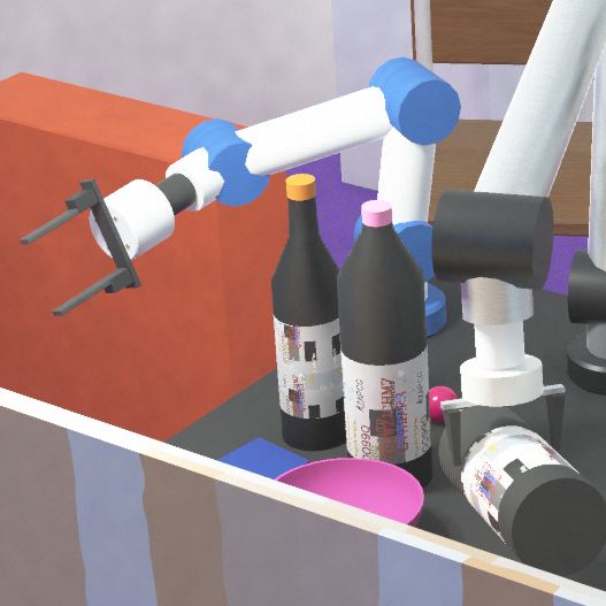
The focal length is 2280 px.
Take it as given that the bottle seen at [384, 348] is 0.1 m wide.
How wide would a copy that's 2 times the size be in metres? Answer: 0.2
